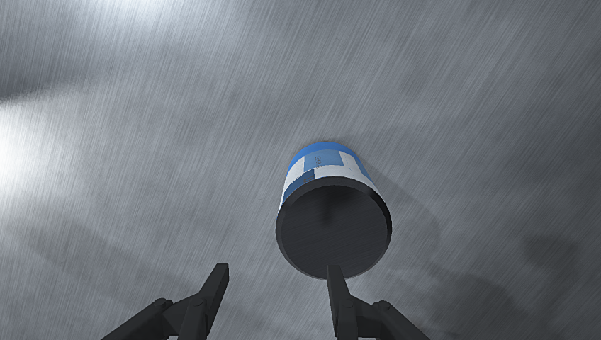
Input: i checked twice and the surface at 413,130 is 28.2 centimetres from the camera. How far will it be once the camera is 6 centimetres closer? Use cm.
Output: 22.2 centimetres
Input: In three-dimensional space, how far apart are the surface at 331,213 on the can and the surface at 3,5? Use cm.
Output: about 32.4 centimetres
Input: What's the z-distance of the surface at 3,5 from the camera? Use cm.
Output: about 26 centimetres
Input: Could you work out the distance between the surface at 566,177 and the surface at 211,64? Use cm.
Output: about 34.4 centimetres
